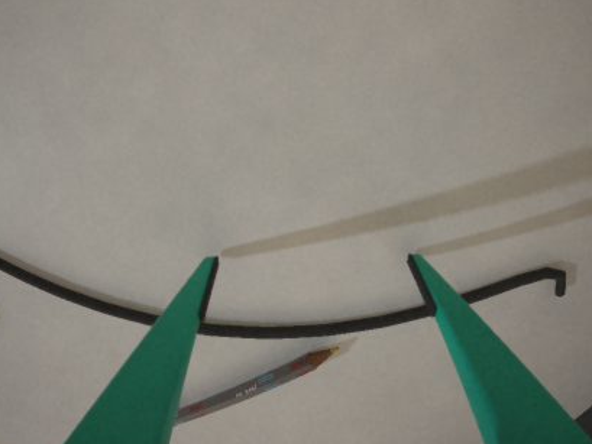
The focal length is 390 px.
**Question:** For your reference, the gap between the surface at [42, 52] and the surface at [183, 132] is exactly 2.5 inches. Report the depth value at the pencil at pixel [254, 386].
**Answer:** 7.1 inches

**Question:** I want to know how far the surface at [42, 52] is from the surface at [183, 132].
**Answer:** 2.5 inches

